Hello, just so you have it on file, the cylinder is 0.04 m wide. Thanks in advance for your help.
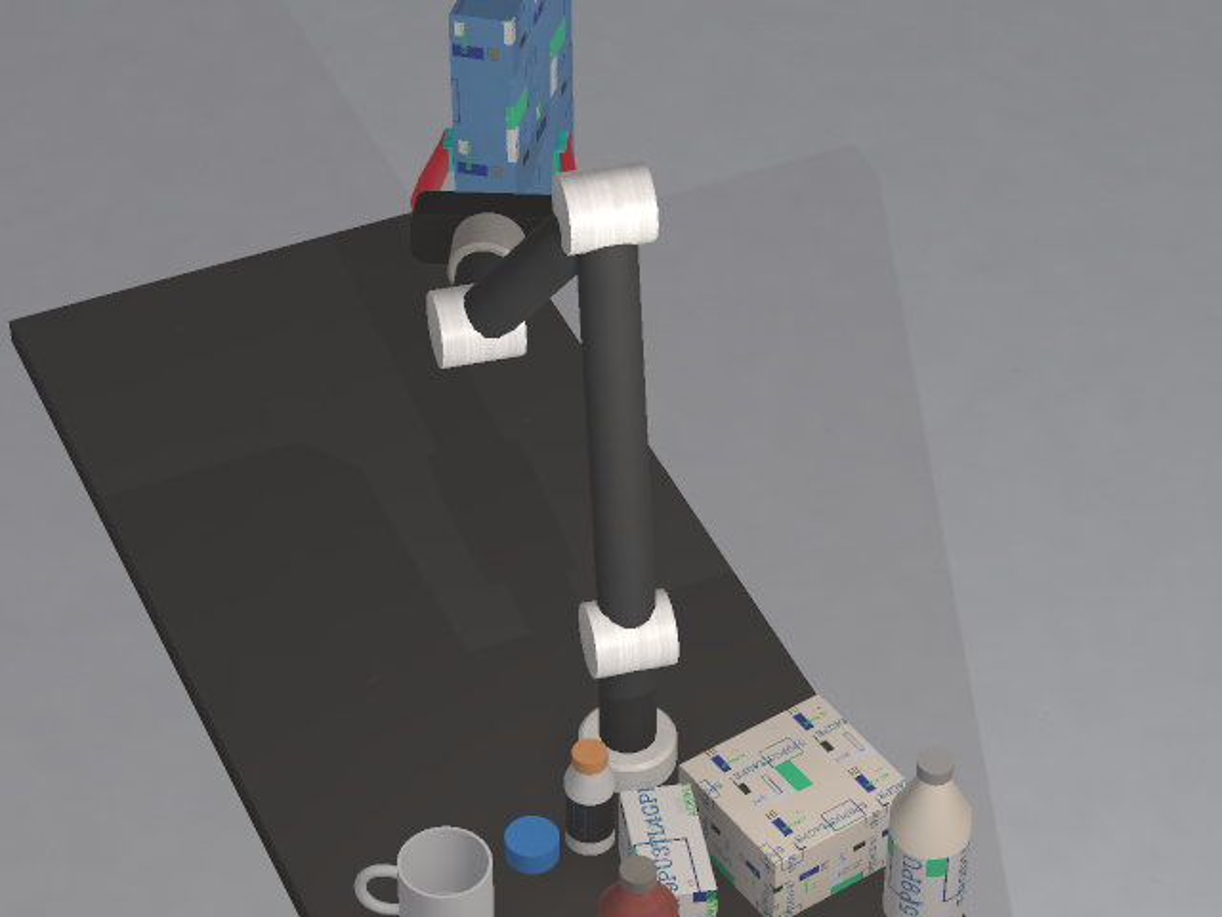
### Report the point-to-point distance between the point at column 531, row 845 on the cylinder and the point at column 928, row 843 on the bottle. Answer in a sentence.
Measured point to point, the point at column 531, row 845 on the cylinder and the point at column 928, row 843 on the bottle are 0.32 m apart.

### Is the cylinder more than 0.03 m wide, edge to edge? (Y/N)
Y.

